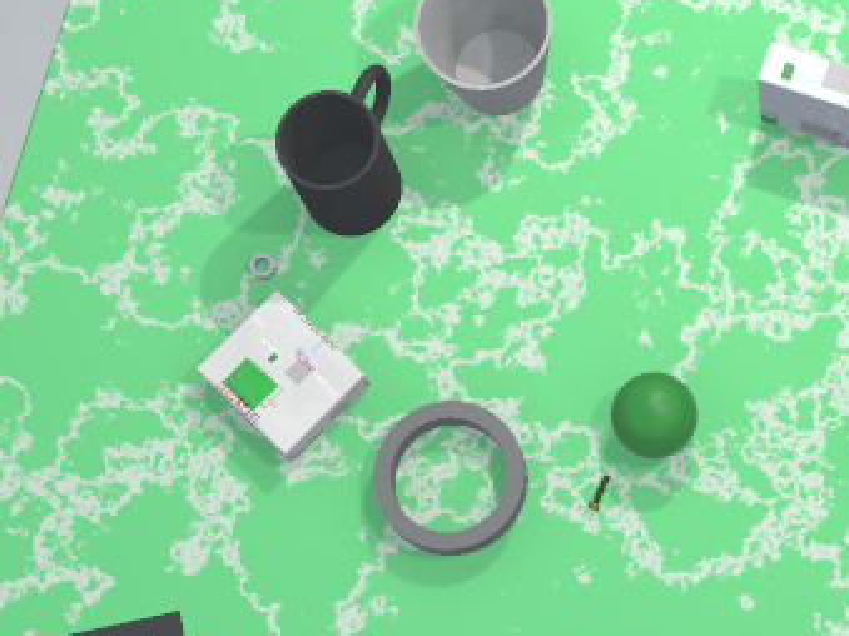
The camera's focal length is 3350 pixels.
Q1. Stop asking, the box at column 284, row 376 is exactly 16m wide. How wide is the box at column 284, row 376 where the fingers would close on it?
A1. It looks closer to 0.09m, so I'd double-check that 16m.

